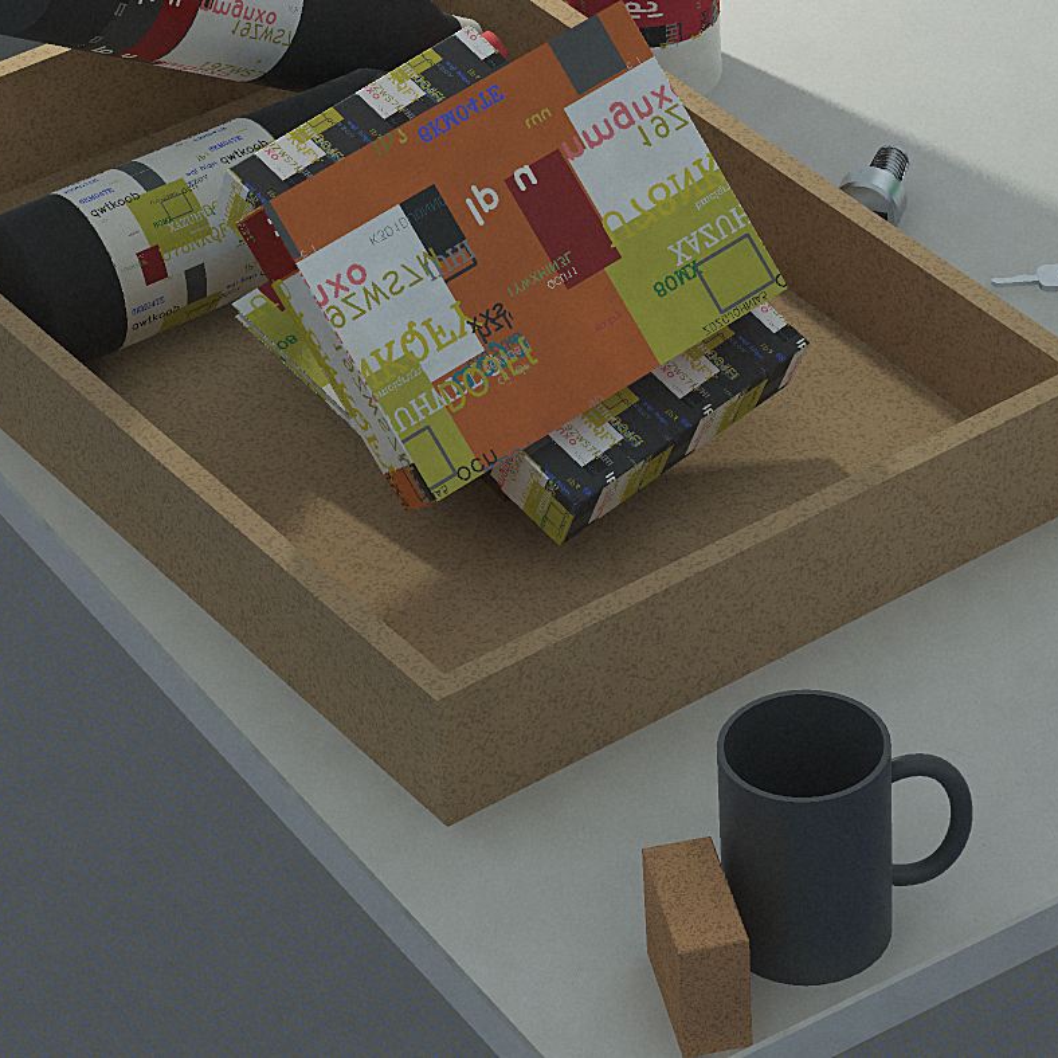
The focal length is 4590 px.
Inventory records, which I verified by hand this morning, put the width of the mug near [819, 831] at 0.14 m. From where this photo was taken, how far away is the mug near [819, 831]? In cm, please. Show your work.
Physical span ≈ 14.0 cm (as stated)
Edge pixels: (720, 840), (969, 831)
Apparent span = √((969 - 720)² + (840 - 831)²) = 249 px
Distance = focal length × physical span / apparent span = 4590 × 14.0 / 249 = 258.1 cm
